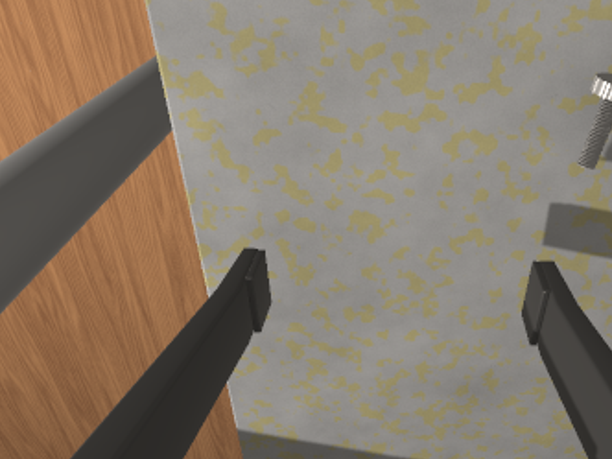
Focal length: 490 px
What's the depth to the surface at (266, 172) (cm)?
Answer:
23.1 cm
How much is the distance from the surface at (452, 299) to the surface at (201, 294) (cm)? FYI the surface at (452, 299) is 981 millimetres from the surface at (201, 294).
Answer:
98.1 cm
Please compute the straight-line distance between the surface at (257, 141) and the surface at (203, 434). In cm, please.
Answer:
145 cm
